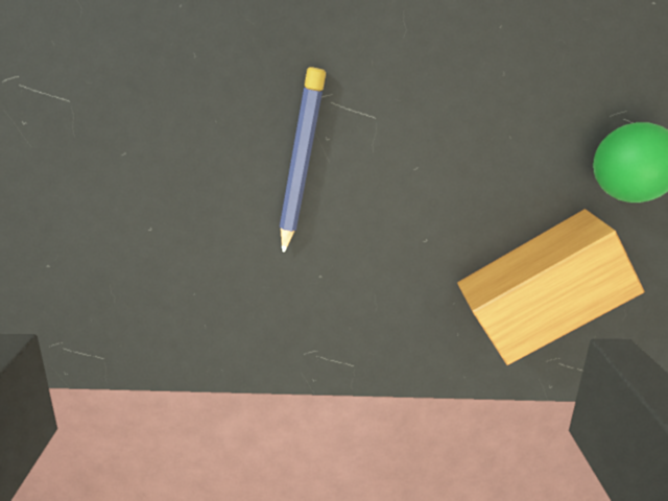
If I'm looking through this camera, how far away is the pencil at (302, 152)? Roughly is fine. Approximately 28 centimetres.
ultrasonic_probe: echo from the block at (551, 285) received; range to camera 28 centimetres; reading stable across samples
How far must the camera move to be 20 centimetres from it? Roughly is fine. That would be 8 centimetres.
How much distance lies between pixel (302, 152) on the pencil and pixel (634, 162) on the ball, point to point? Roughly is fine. 16 centimetres
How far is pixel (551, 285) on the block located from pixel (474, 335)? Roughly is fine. It comes to 7 centimetres.
